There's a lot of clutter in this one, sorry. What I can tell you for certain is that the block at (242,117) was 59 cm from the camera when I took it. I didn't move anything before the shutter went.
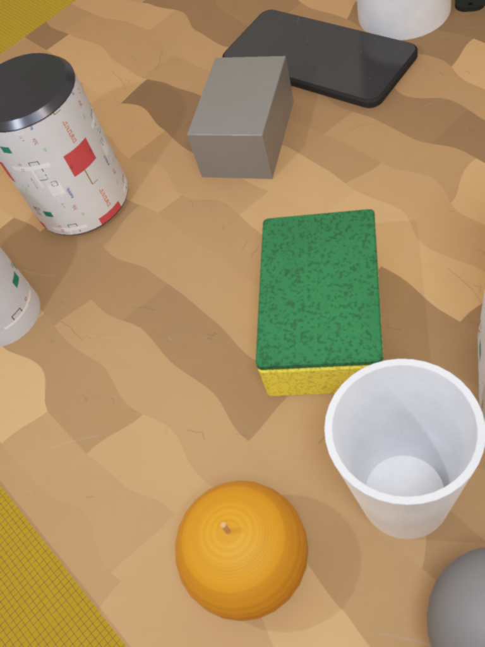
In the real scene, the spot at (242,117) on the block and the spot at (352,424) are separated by 31 cm, point to point.
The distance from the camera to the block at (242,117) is 59 cm.
